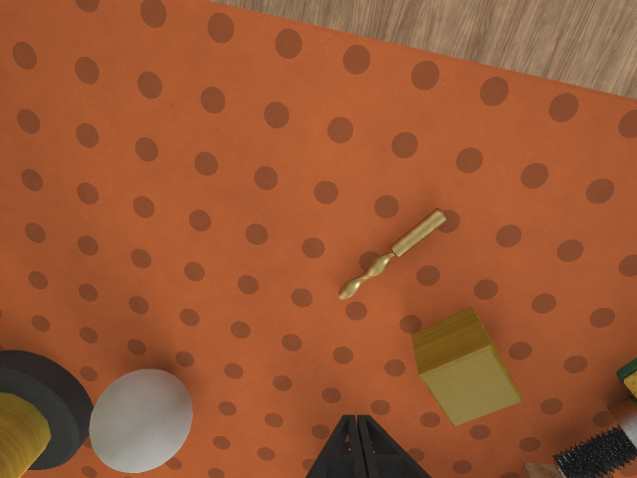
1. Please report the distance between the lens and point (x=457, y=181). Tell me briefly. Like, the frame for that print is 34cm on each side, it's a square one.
Its depth is about 20cm.
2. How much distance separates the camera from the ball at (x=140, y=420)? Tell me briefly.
I'd say 21.7cm.
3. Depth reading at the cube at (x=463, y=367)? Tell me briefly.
19.5cm.
